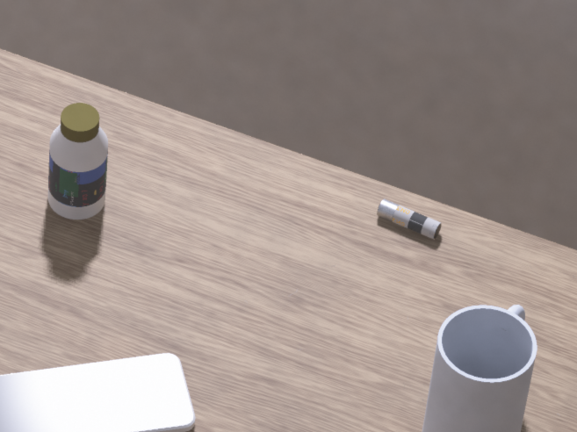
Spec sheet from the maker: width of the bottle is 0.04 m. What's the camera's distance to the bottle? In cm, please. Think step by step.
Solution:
Actual size = 4.0 cm (as stated)
Opposite edges: (49, 160), (107, 162)
Size in pixels = sqrt((107 - 49)^2 + (162 - 160)^2) = 58 px
Focal length ≈ 3670 px
Distance from the camera = focal length * actual size / size in pixels = 3670 * 4.0 / 58 = 253.1 cm
